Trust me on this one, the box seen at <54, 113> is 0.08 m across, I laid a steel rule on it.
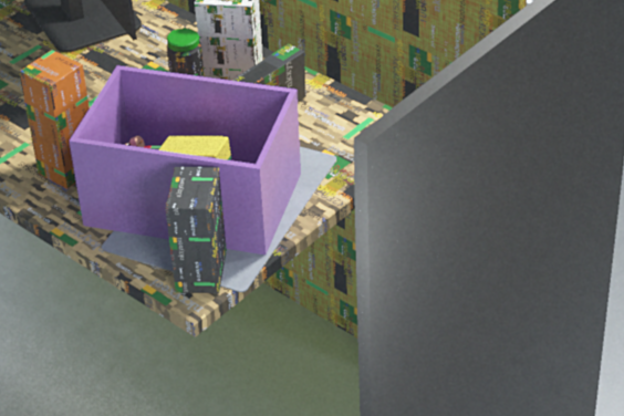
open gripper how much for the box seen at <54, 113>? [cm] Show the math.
Physical size = 8.0 cm, as given
So the width is 8.0 cm.
